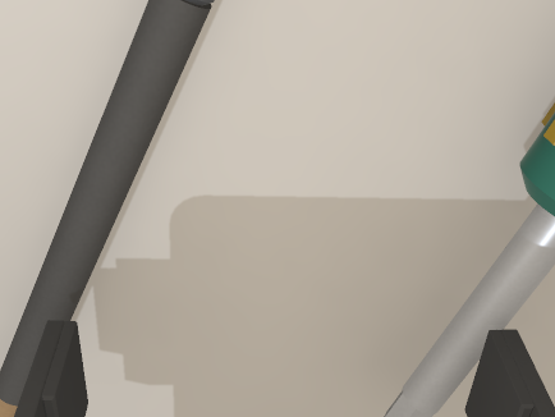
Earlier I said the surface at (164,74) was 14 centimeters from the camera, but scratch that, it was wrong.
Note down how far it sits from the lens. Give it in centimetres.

10.8

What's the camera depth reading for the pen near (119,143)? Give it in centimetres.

11.3

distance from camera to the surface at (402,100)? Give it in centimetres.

12.3

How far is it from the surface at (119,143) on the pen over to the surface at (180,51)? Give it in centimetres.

1.8

